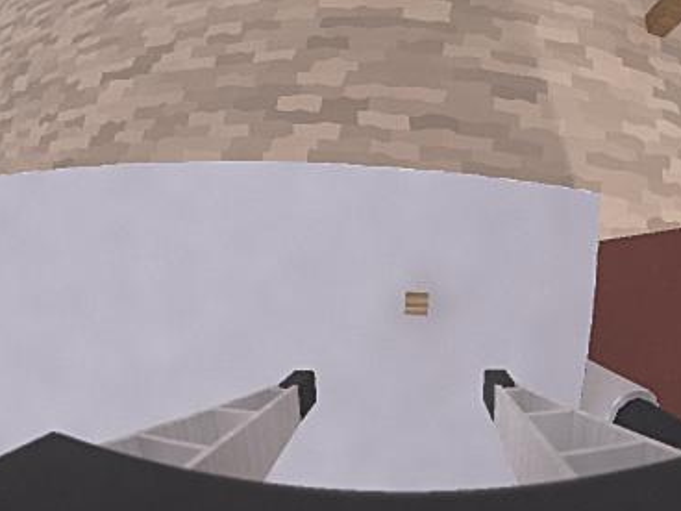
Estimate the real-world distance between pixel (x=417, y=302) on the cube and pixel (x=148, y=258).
~36.9cm
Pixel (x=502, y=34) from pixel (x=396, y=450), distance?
~127cm
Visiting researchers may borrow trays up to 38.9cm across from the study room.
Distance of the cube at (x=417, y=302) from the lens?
~41.1cm
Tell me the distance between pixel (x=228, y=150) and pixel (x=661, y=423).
~129.6cm
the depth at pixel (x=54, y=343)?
~54.4cm
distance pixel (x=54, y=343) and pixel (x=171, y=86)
~108.5cm
